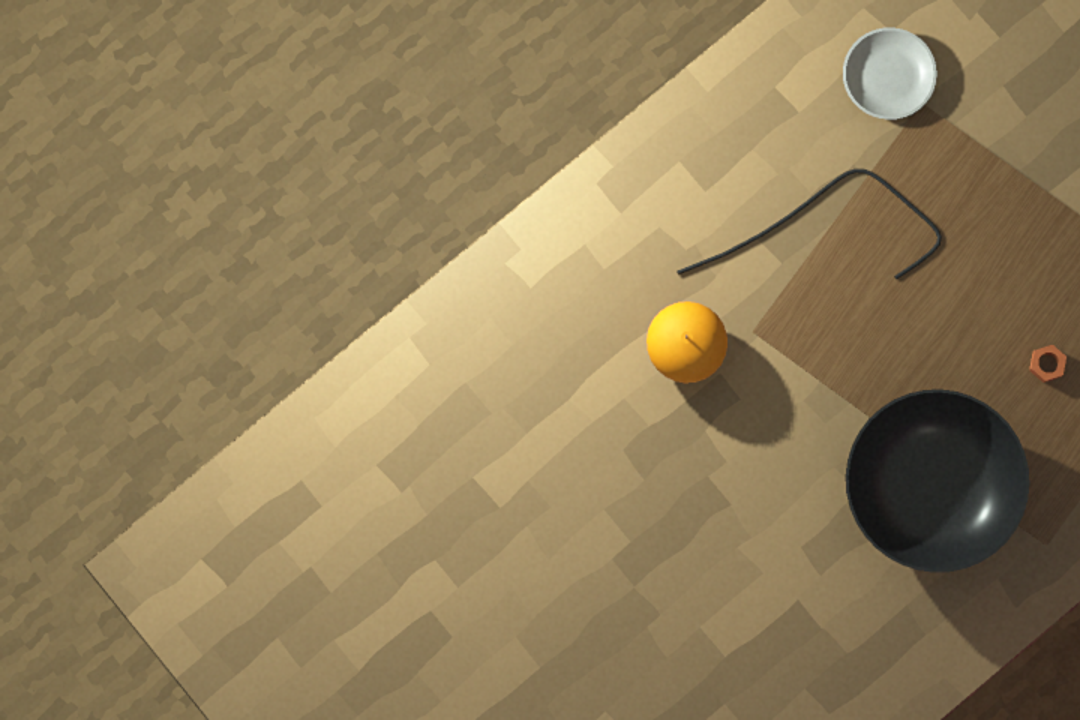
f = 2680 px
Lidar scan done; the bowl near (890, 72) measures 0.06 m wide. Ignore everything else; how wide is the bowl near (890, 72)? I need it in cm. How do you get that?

True size ≈ 6.0 cm (given)
No estimate is needed, so the answer is 6.0 cm.
